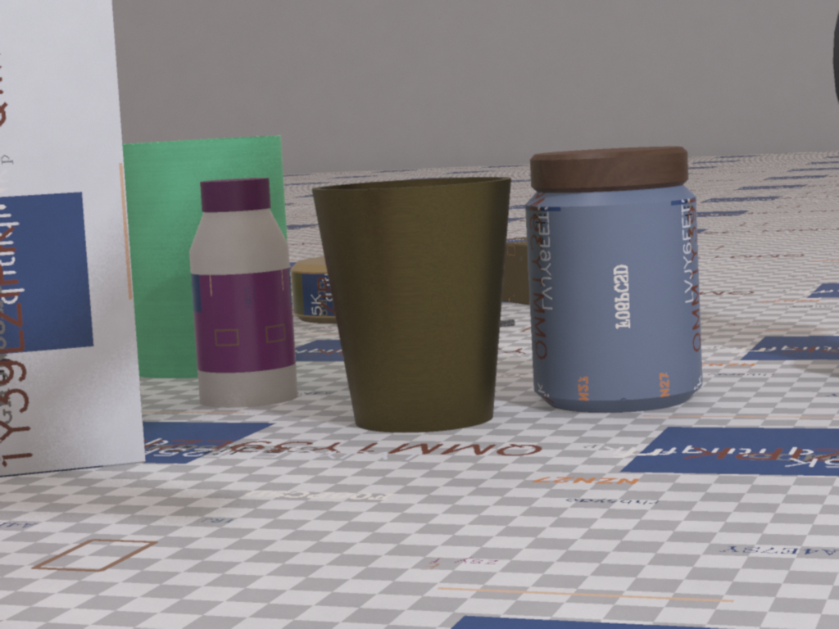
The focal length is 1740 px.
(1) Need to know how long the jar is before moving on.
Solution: approximately 102 millimetres
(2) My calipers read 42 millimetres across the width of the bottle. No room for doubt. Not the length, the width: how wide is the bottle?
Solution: 42 millimetres
